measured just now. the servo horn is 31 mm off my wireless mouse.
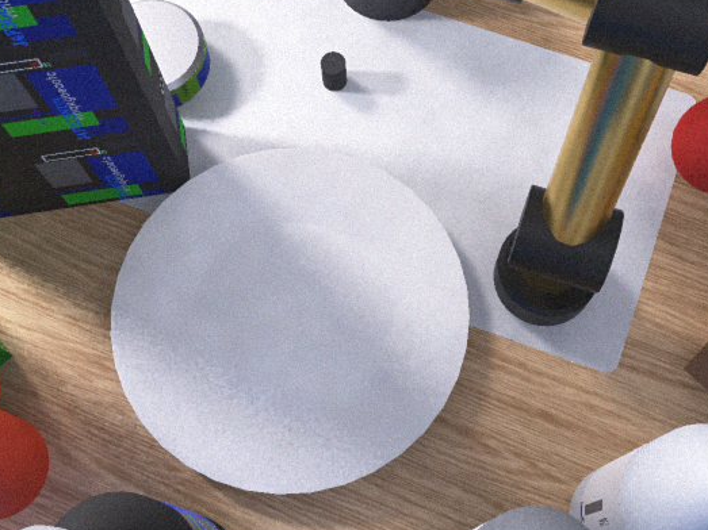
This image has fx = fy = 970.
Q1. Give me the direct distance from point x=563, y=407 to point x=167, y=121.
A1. Around 348 mm.

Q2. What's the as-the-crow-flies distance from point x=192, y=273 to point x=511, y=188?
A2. Around 251 mm.

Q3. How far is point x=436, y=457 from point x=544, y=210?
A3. Around 198 mm.

